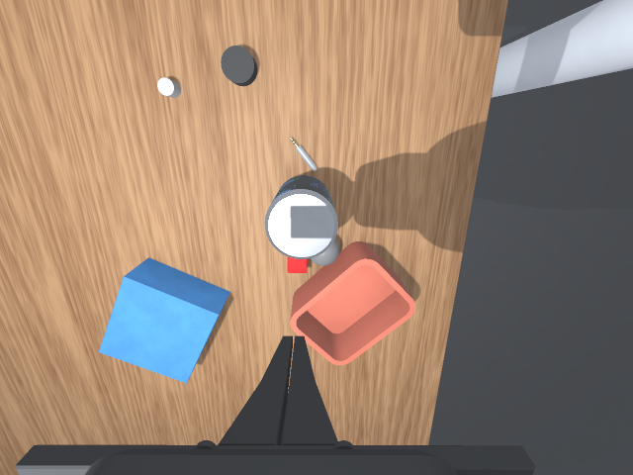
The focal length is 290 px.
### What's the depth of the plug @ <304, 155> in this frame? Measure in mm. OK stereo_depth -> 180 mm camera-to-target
180

